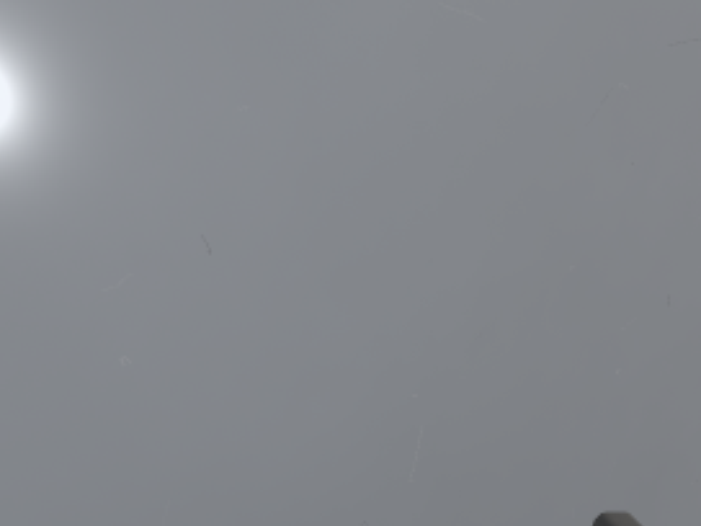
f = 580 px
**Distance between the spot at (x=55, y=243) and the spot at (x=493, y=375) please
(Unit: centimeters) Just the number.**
16

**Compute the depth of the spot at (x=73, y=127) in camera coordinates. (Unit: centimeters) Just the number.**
13.4

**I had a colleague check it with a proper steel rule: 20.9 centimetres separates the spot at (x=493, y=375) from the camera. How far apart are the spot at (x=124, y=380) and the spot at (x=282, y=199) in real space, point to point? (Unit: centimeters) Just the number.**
6.2

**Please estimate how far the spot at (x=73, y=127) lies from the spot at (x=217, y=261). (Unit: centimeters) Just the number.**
4.5

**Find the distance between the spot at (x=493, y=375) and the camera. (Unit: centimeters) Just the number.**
20.9

